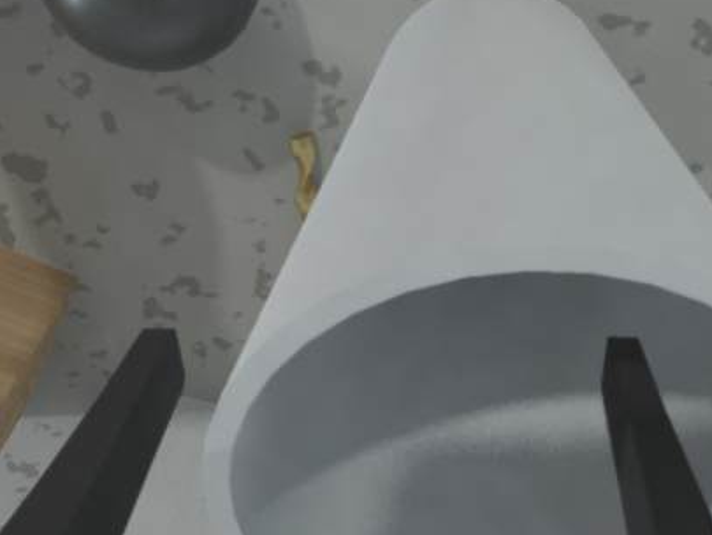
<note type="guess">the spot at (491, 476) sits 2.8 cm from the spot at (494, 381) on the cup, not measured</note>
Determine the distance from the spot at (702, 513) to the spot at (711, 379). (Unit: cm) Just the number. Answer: 3.5
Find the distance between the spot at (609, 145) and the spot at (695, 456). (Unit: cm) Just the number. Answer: 5.2
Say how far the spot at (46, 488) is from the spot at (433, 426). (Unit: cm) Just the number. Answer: 6.4
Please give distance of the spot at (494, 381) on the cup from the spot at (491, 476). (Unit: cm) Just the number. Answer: 2
